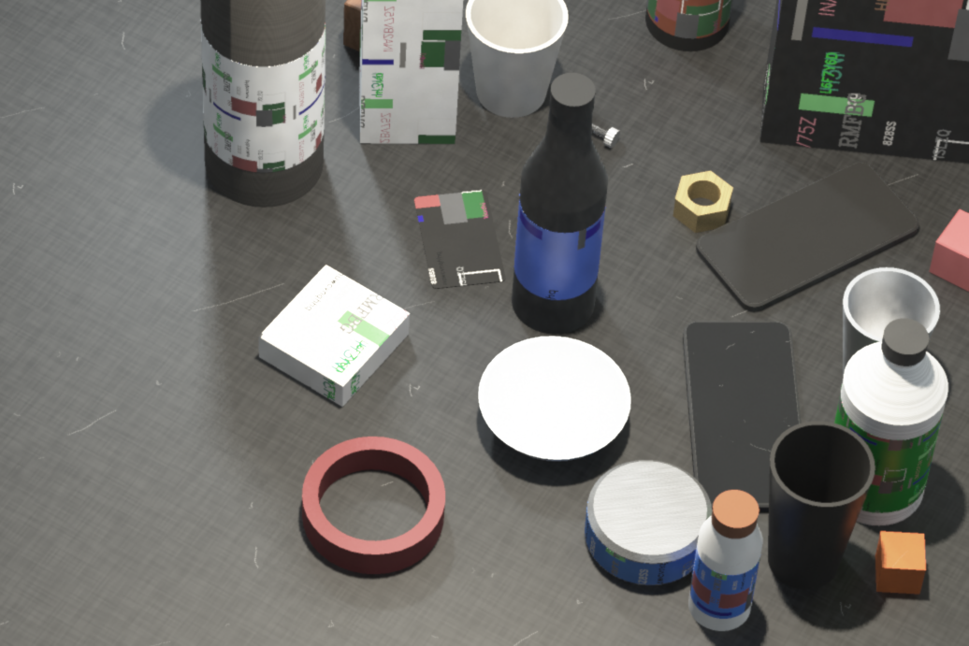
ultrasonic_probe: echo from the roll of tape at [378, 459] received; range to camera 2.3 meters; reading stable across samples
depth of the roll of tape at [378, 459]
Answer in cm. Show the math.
Distance from the camera = 230.0 cm, as given
Answer: 230.0 cm
